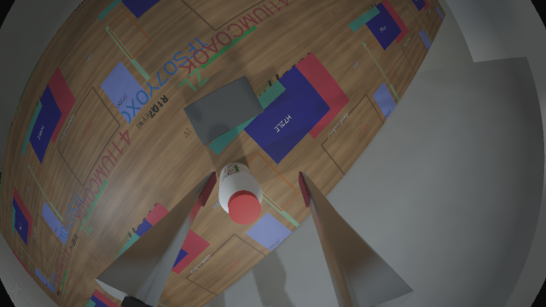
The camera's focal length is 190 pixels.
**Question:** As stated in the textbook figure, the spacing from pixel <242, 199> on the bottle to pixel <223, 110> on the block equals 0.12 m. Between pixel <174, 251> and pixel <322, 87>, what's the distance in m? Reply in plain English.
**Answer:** The distance from pixel <174, 251> to pixel <322, 87> is 0.305 m.

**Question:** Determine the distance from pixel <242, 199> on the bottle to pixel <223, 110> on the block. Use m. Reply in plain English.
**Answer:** The 3D distance between pixel <242, 199> on the bottle and pixel <223, 110> on the block comes to 0.12 m.

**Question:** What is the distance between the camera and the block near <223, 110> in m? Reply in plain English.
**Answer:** The block near <223, 110> has a depth from the camera of 0.225 m.

